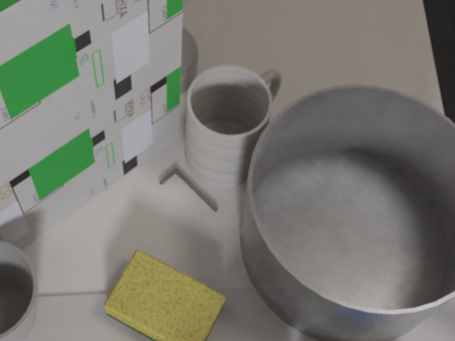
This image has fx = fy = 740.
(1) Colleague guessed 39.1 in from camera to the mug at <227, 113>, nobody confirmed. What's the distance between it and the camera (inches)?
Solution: The mug at <227, 113> sits about 29.2 in away.
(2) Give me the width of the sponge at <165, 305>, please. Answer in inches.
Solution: That'd be about 2.4 in.
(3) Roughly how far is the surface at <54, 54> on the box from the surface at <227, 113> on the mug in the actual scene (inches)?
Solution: Straight line: 11 in.
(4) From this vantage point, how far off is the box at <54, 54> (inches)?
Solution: It's about 19.6 in away.
